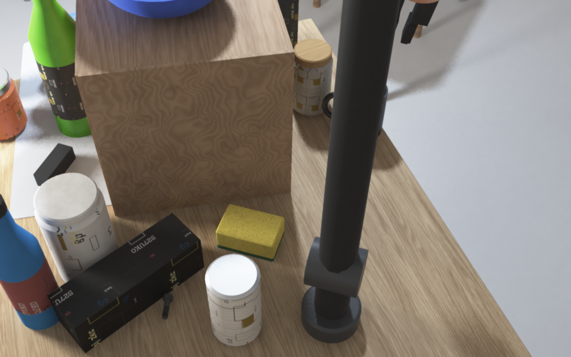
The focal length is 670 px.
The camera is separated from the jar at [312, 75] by 109.2 centimetres.
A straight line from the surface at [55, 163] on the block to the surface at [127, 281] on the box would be 28.9 centimetres long.
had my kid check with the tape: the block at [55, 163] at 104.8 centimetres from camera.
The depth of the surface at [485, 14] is 239.7 centimetres.
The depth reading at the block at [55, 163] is 104.8 centimetres.
